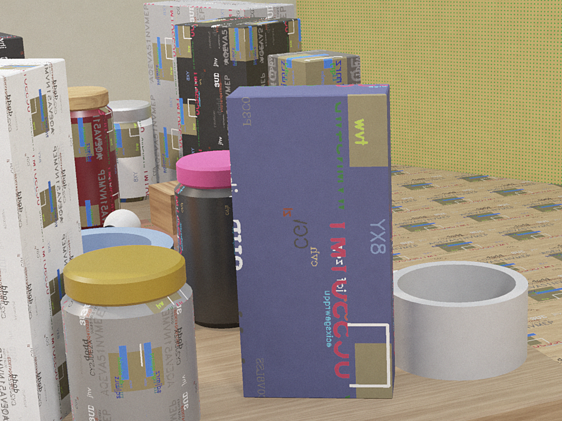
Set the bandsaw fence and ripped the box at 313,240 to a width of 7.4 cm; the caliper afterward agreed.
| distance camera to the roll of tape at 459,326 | 54.4 cm. |
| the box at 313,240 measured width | 7.4 cm. |
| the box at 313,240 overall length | 15.1 cm. |
